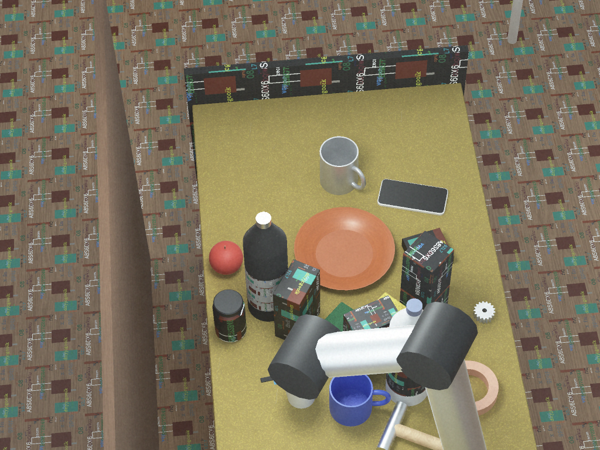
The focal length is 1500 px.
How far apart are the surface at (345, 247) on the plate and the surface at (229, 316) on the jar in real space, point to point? 0.35 metres.
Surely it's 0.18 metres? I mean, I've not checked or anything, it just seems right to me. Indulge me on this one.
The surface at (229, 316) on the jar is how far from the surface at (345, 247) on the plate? 0.35 metres.
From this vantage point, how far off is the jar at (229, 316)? 3.02 metres.
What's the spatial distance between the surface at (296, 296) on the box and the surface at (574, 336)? 1.14 metres.
